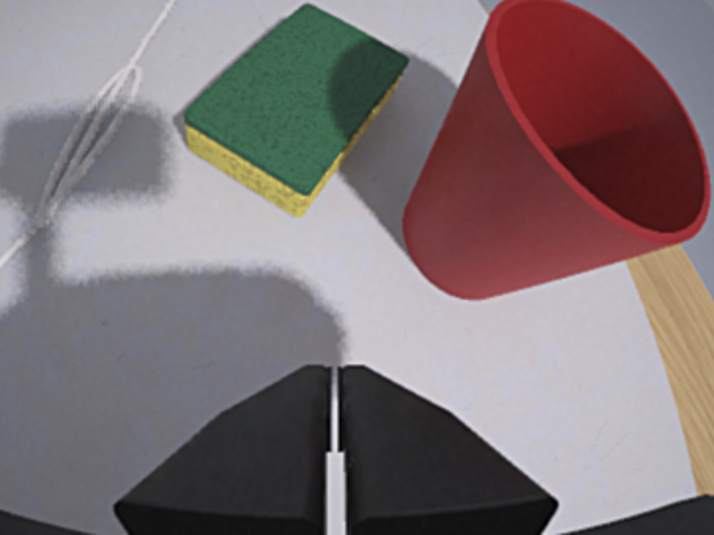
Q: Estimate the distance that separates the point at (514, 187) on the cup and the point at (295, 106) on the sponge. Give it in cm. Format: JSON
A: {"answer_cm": 9.6}
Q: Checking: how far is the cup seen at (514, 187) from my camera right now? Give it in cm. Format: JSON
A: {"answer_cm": 10.4}
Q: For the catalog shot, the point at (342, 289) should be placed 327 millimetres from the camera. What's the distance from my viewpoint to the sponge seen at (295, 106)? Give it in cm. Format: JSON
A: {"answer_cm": 16.4}
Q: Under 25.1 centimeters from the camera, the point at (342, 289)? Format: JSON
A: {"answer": true}
